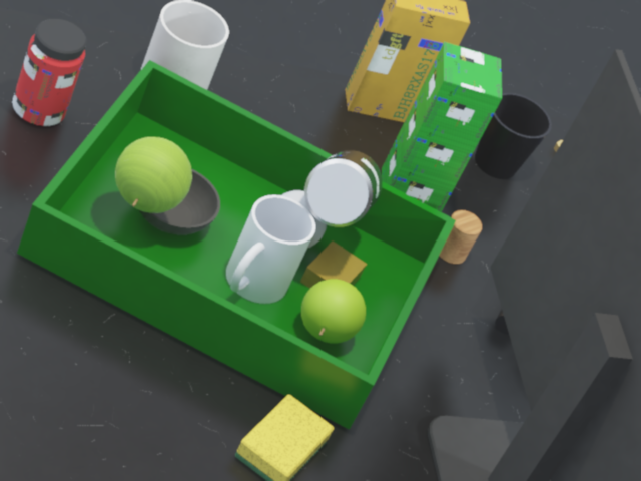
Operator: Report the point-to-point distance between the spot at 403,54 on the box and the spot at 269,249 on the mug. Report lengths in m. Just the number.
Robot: 0.4
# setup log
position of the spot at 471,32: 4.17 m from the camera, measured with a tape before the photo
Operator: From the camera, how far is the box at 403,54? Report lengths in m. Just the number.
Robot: 2.3
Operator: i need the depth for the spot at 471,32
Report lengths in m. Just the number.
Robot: 4.17
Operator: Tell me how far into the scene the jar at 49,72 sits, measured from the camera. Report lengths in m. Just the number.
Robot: 2.09
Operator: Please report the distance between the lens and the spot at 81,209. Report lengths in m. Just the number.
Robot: 2.08
